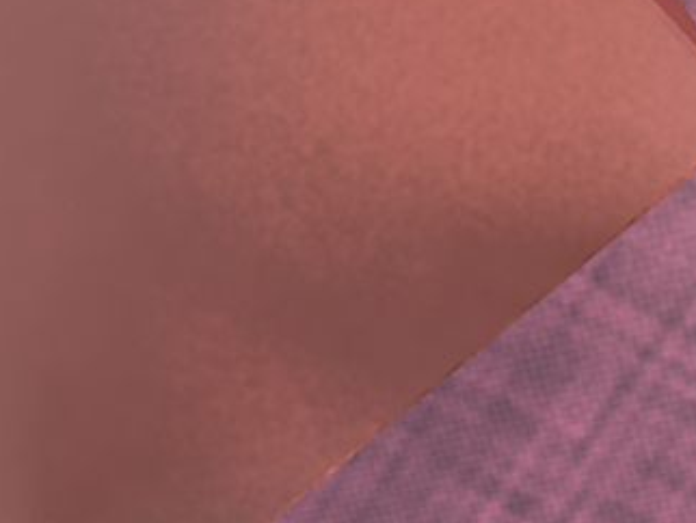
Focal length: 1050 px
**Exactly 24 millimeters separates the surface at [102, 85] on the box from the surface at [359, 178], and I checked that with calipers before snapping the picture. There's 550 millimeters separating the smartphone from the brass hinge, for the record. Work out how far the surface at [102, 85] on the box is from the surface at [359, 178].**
According to the information above, 24 millimeters.

